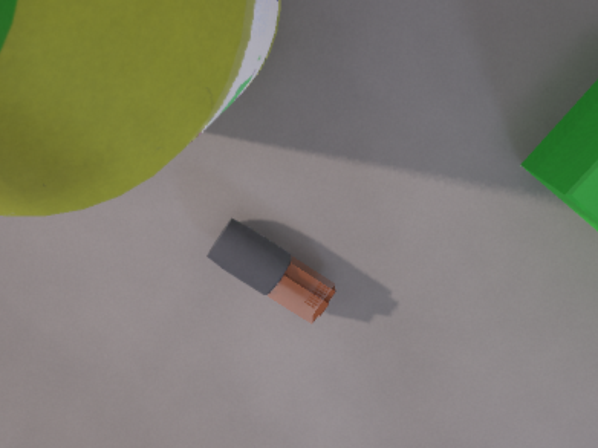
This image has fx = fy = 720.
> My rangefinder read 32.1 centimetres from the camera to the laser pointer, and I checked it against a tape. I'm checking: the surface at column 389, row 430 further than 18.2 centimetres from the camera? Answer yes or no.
Yes.
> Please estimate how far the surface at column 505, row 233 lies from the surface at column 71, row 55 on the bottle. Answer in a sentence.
The straight-line distance between the surface at column 71, row 55 on the bottle and the surface at column 505, row 233 is 15.2 centimetres.
